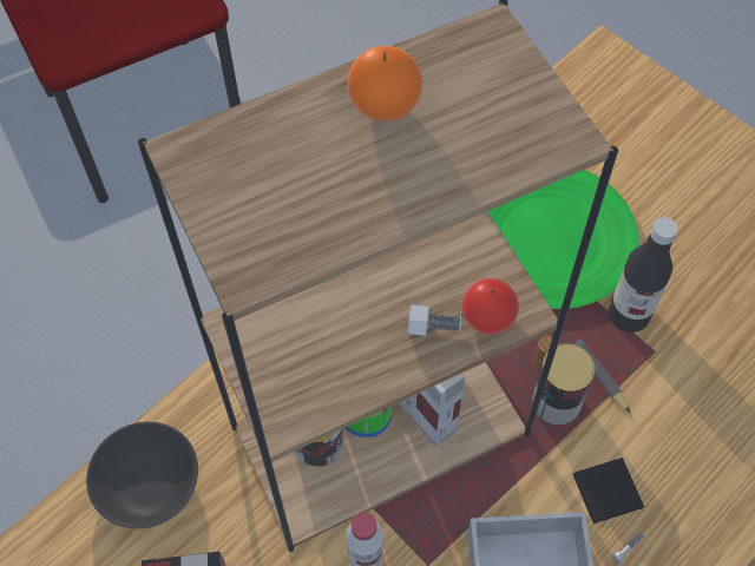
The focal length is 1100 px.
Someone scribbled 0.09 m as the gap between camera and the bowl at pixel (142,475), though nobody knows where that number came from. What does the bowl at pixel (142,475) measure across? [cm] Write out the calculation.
Distance from the camera ≈ 141.2 cm
Edges: (102, 515), (182, 435)
Apparent span = √((182 - 102)² + (515 - 435)²) = 113 px
Physical span = distance from the camera · apparent span / focal length = 141.2 · 113 / 1100 = 14.5 cm
